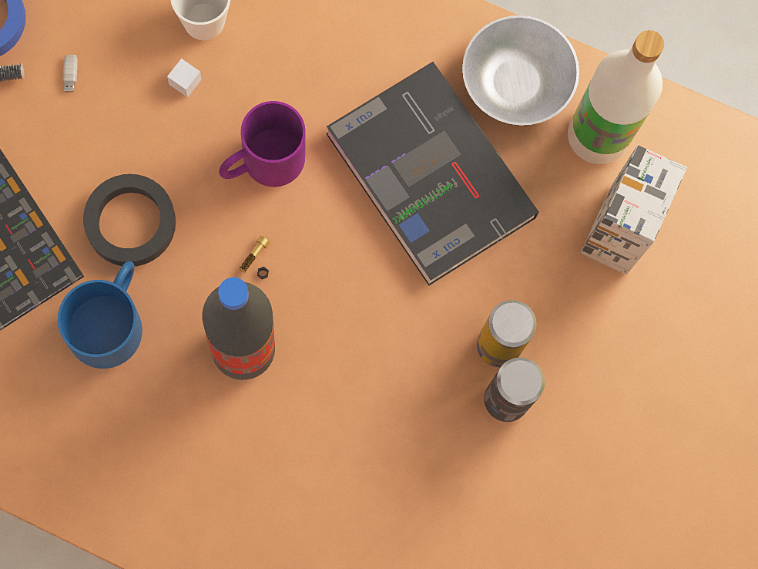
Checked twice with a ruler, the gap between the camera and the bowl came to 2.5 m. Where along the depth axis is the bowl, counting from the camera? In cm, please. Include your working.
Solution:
Distance from the camera: about 250.0 cm (given)
No estimate is needed, so the answer is 250.0 cm.
